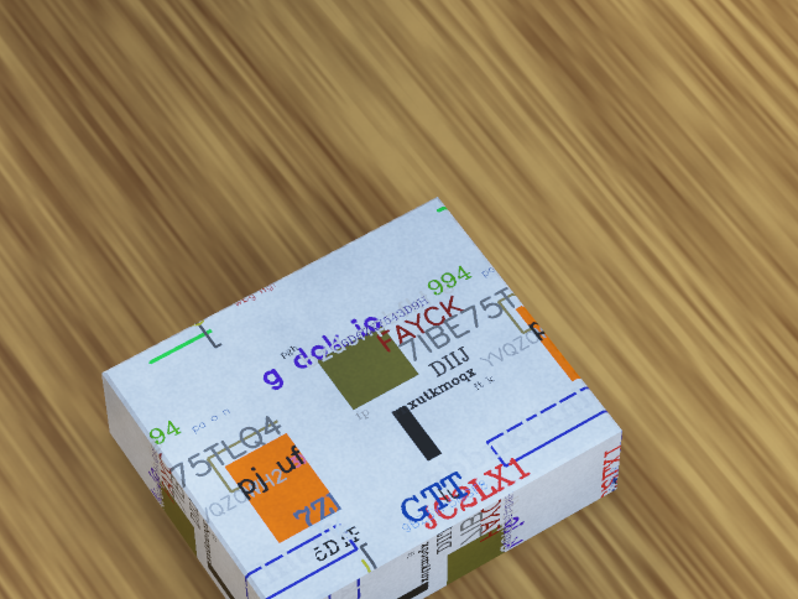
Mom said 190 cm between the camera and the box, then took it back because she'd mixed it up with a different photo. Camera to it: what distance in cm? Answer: 74.2
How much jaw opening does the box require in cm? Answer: 9
